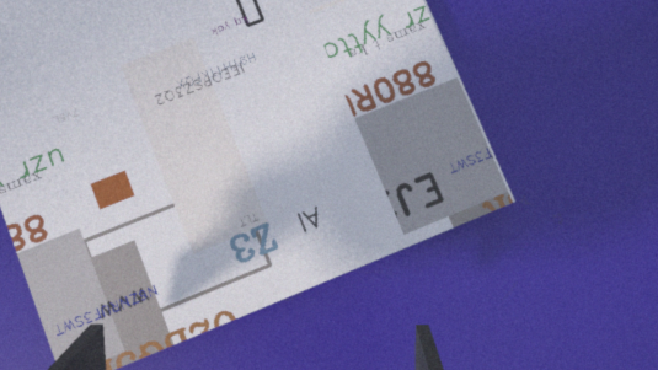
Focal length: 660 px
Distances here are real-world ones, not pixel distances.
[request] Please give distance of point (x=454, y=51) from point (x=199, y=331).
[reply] approx 4.5in
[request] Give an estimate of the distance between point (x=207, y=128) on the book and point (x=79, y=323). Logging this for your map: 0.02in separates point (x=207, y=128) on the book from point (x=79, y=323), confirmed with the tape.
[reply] Roughly 2.5in. The 0.02in figure must have the wrong number or unit.
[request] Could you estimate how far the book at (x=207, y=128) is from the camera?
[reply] Estimated at 7.4in.
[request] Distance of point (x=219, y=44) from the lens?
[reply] Somewhere near 7.5in.
